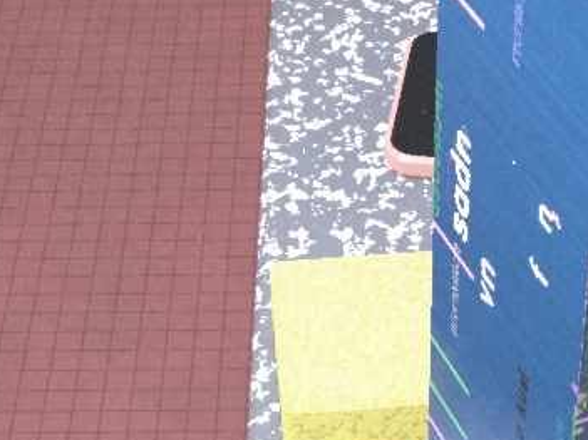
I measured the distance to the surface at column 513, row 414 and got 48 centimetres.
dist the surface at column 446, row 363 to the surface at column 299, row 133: 26.7 centimetres
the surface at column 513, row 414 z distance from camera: 48 centimetres
